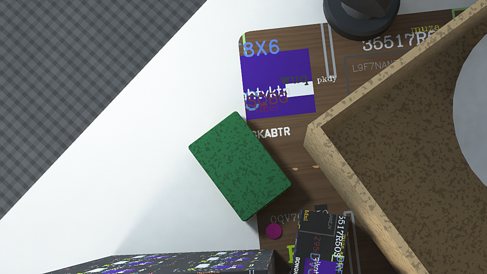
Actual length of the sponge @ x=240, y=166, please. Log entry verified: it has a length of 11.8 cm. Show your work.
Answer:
Physical size ≈ 11.8 cm, as given
So the length is 11.8 cm.
